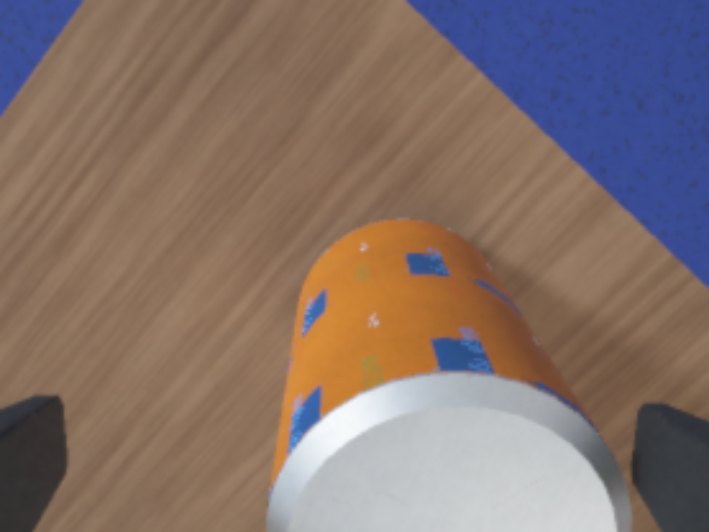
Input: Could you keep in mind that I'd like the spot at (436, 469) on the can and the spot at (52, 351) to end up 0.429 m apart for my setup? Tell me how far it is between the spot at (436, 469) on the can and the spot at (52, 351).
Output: around 0.169 m
